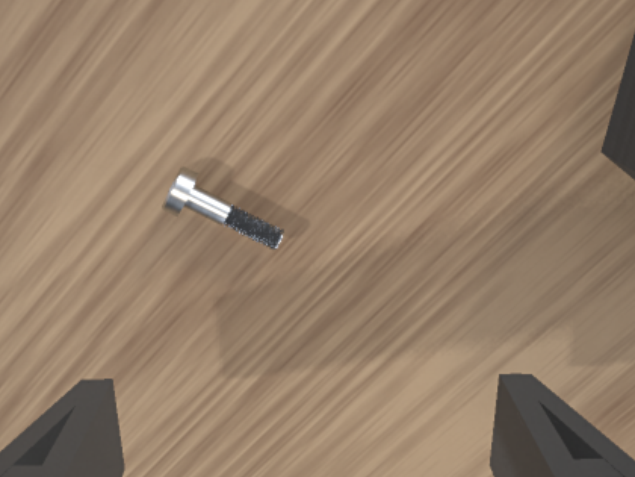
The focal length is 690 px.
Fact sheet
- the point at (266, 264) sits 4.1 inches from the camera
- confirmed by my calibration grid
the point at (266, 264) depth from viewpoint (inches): 4.1
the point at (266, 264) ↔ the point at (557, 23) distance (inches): 2
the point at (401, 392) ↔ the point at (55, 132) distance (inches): 2.6
